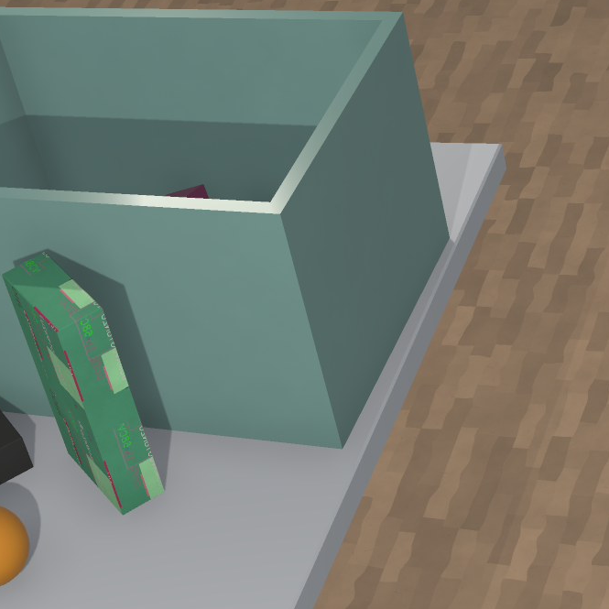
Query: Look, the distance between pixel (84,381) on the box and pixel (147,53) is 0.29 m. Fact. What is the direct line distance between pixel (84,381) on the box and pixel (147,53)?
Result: 0.29 m
